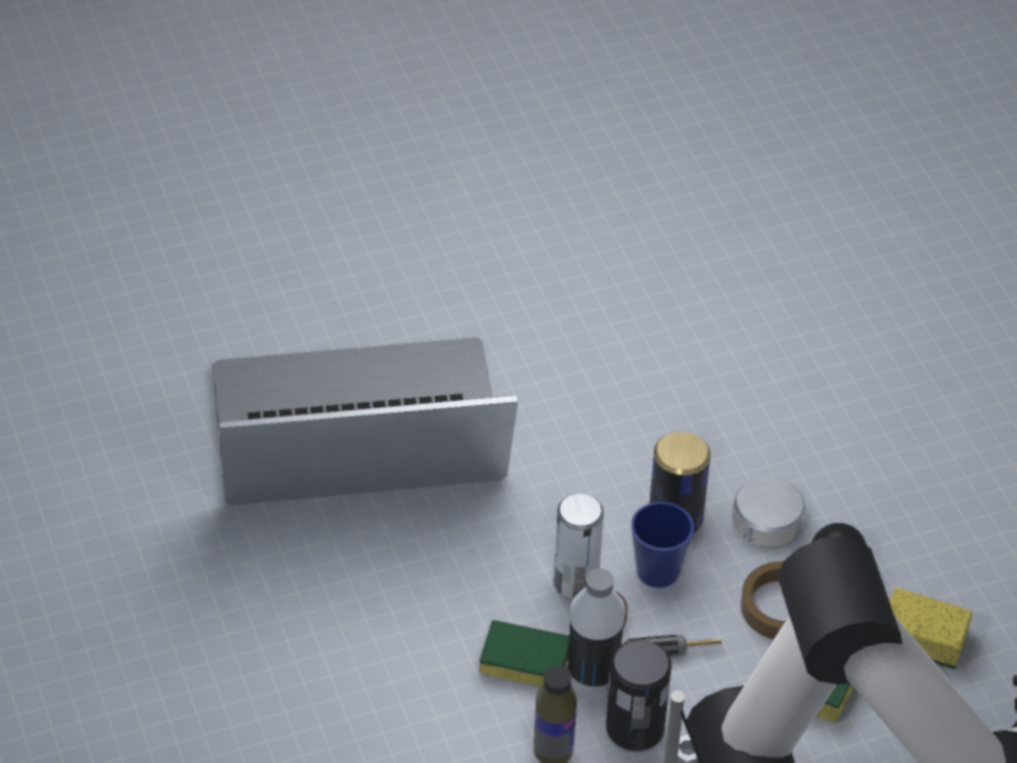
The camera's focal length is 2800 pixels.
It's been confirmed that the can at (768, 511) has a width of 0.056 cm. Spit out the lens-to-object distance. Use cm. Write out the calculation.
0.056 cm can't be right, so I'll go by the picture.
Real size ≈ 8.5 cm
Opposite edges: (732, 511), (805, 511)
Size in pixels = 805 - 732 = 73 px
Depth = focal length × real size / size in pixels = 2800 × 8.5 / 73 = 326.0 cm
